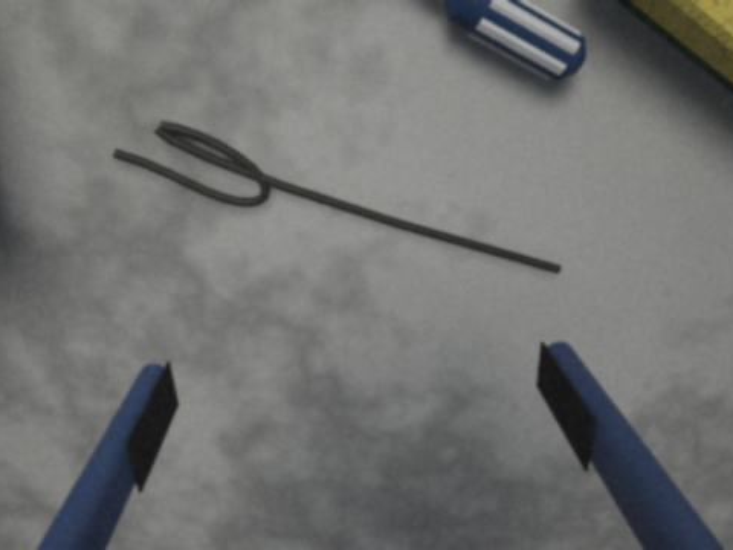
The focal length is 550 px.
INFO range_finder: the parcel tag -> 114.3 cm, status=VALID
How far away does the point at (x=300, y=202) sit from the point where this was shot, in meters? 0.179 m
